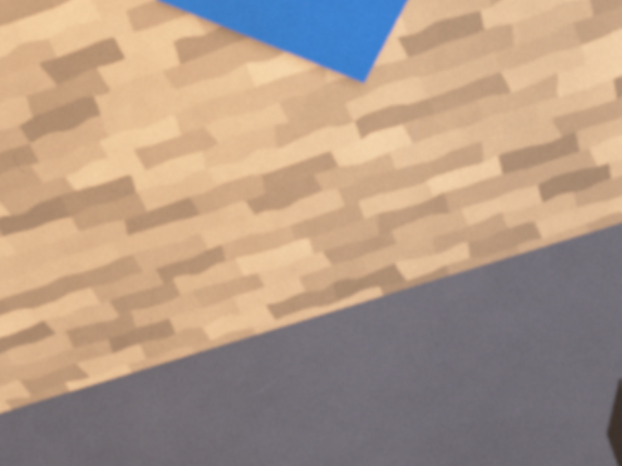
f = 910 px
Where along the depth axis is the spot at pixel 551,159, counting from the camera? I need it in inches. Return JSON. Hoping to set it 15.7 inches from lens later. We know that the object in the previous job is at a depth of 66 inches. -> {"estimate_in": 14}
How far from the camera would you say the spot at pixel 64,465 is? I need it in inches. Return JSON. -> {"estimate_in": 17.3}
